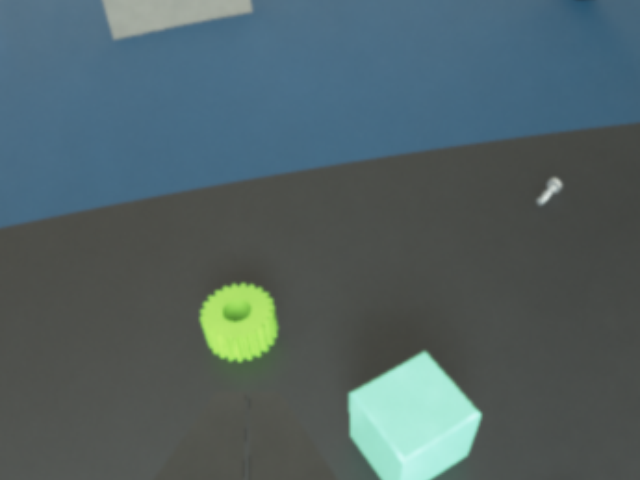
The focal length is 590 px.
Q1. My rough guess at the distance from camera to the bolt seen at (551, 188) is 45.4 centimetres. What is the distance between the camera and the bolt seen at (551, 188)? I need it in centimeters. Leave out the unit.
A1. 38.2

